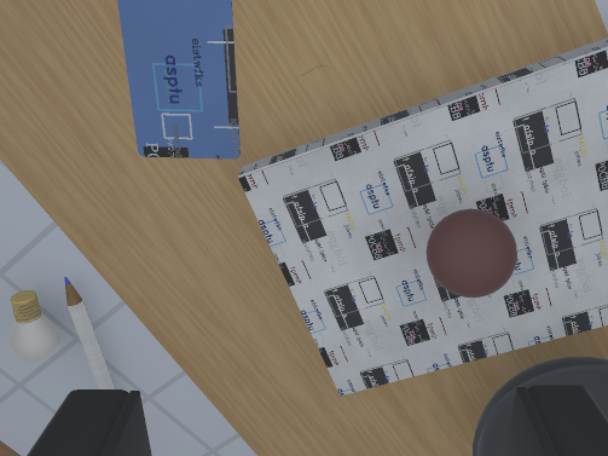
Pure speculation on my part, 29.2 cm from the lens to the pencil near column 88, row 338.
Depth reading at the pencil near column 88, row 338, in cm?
The range from the camera to the pencil near column 88, row 338 is 35.1 cm.
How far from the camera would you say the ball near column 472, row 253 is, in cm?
Seen from the camera, the ball near column 472, row 253 lies at a depth of 25.1 cm.
